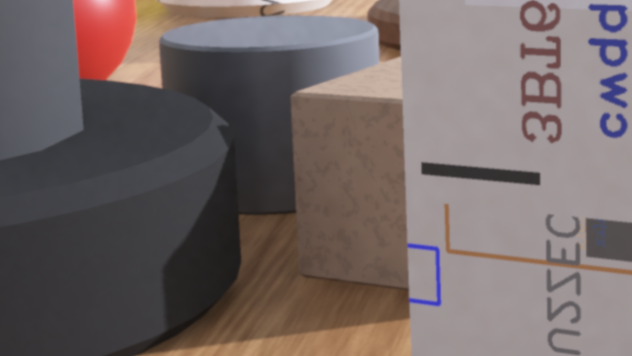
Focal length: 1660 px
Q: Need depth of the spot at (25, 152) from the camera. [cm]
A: 31.3
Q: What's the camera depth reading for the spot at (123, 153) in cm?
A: 31
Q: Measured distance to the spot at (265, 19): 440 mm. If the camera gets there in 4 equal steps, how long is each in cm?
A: 11
